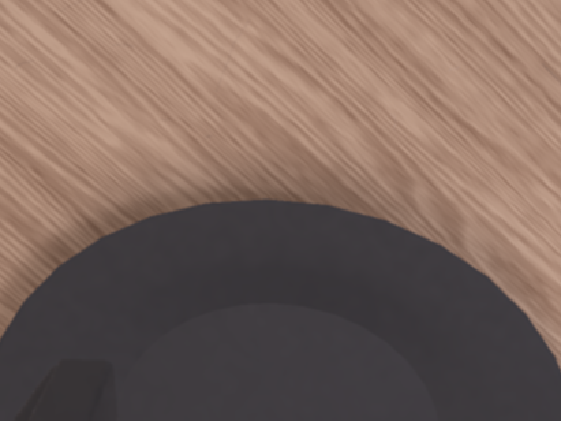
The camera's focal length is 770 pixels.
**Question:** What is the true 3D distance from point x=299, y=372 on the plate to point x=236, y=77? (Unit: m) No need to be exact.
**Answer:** 0.13

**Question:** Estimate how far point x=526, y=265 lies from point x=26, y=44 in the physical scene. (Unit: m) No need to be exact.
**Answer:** 0.22

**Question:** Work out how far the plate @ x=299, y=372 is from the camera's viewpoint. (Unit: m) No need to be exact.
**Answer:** 0.34

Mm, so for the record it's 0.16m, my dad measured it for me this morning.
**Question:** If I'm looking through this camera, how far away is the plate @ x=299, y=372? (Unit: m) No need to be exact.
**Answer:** 0.16

